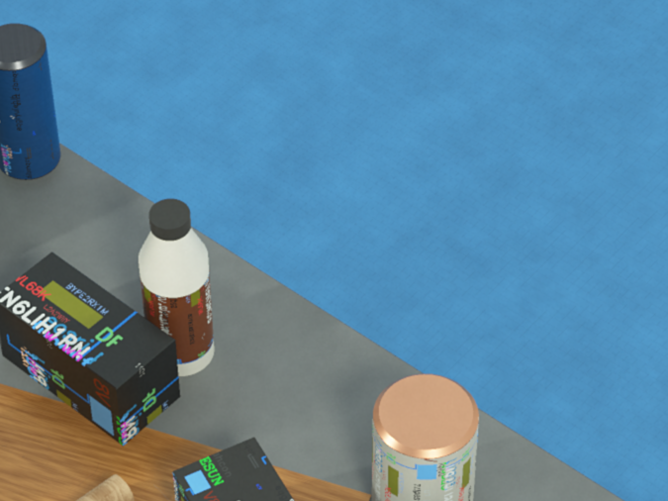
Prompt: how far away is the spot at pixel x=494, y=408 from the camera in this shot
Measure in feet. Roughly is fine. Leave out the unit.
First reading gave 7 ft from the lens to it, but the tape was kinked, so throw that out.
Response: 9

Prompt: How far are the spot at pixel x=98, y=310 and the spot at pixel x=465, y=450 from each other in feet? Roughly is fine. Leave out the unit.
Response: 1

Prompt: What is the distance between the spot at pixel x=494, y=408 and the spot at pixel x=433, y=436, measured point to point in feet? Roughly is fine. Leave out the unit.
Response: 4

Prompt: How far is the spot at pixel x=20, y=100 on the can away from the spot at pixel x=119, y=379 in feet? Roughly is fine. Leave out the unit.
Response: 1

